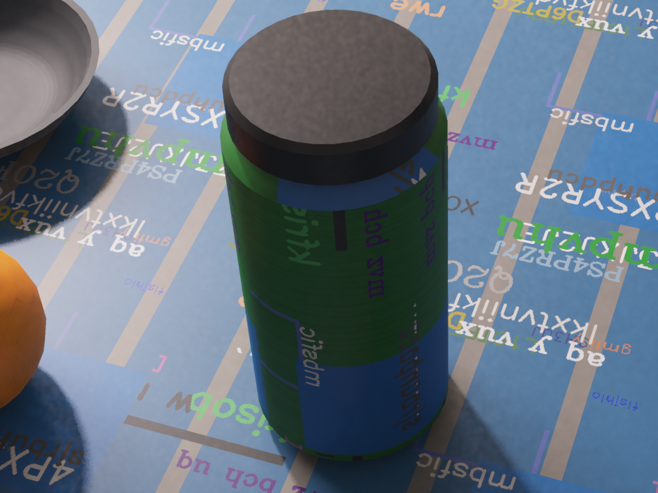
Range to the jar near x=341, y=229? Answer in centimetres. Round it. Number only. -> 42
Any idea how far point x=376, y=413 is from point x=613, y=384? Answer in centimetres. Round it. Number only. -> 9
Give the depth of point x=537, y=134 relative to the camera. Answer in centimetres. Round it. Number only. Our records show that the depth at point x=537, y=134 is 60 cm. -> 60
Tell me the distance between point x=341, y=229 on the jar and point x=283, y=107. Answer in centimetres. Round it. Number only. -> 4
